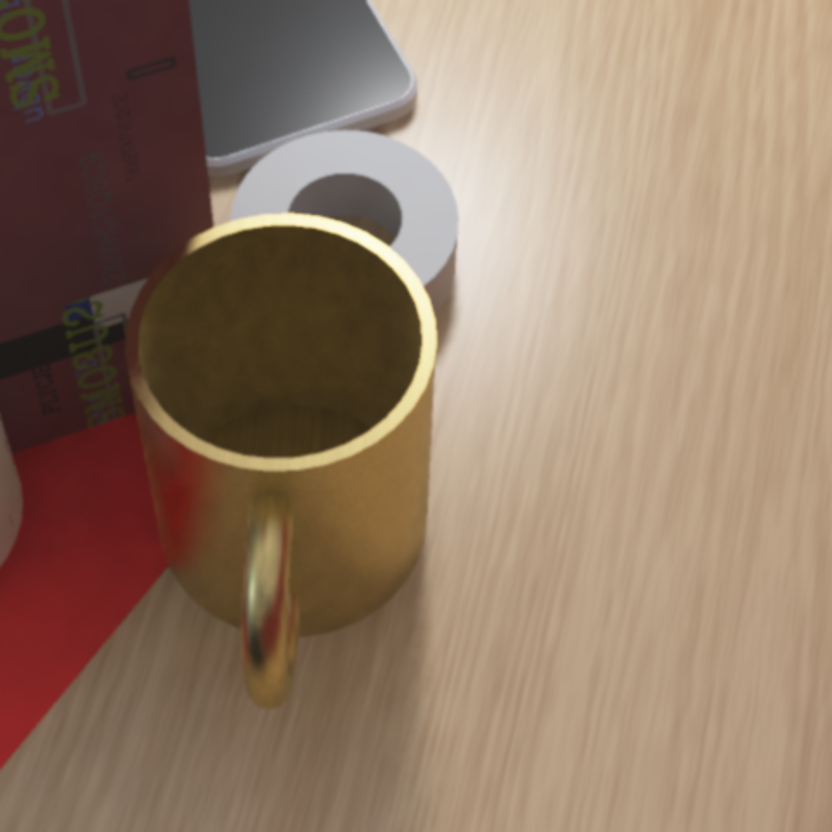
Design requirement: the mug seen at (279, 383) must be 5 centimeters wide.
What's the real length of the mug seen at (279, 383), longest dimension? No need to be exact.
11 centimeters

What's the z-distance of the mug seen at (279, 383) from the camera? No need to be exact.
51 centimeters

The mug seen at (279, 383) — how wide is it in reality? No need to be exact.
7 centimeters

